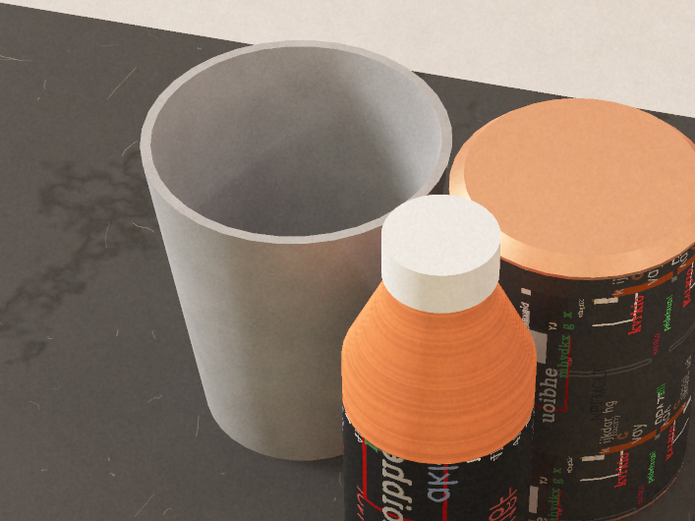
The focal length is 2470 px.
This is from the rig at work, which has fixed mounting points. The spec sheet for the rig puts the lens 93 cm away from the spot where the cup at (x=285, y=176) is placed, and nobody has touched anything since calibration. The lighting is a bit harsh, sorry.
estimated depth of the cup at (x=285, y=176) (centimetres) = 93
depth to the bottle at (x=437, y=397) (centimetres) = 76.5
